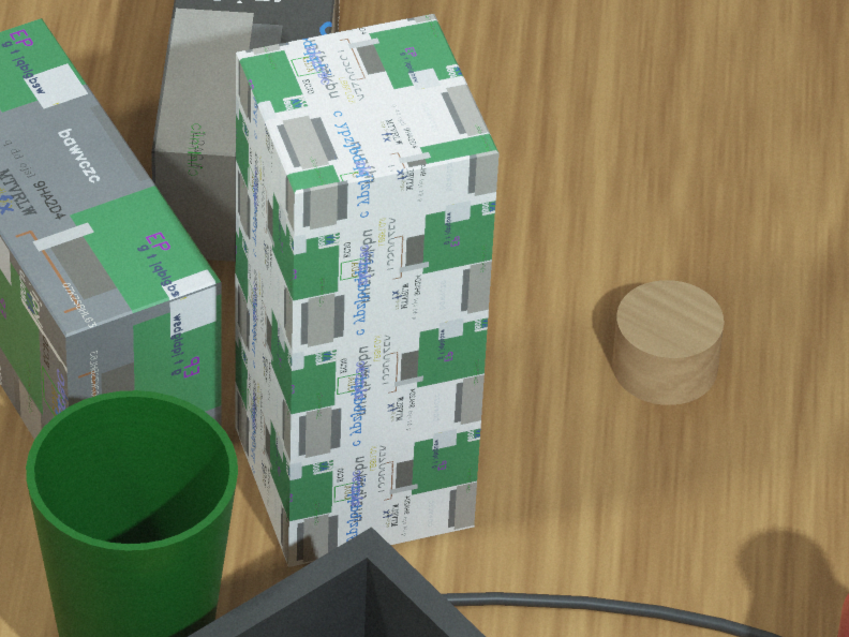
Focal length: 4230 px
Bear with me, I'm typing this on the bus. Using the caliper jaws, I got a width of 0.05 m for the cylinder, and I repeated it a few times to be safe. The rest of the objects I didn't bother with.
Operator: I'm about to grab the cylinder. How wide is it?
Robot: 0.05 m
